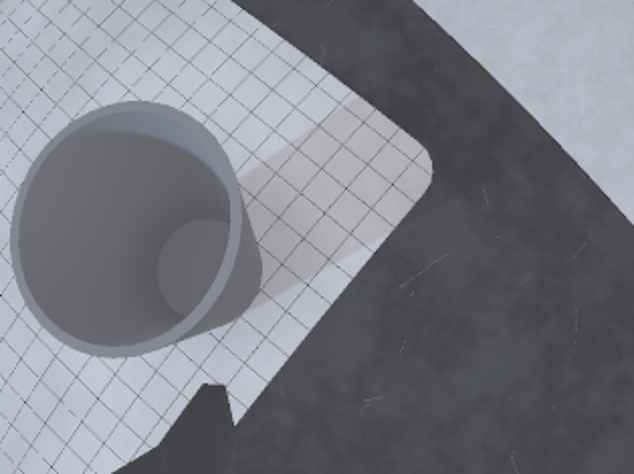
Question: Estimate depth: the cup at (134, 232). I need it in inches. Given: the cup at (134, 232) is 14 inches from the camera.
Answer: 14 inches

